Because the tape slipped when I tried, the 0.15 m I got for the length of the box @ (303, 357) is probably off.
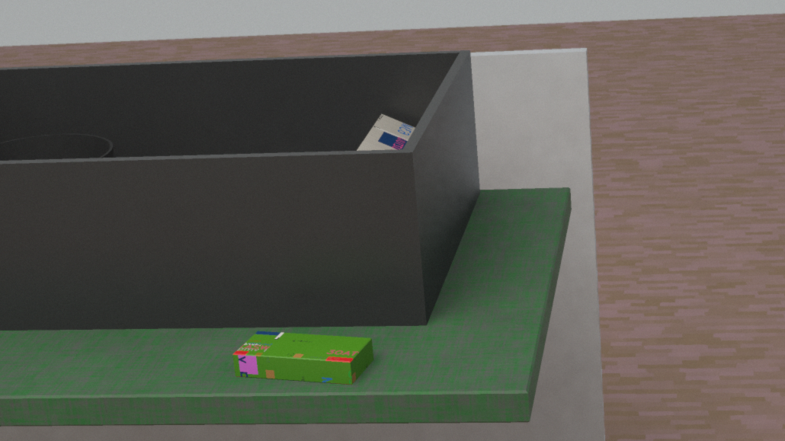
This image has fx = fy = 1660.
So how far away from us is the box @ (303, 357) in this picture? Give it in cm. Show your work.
Actual size ≈ 12.2 cm
Endpoints: (233, 353), (371, 362)
Apparent size = √((371 − 233)² + (362 − 353)²) = 138 px
Distance from the camera = focal length × actual size / apparent size = 1660 × 12.2 / 138 = 146.8 cm
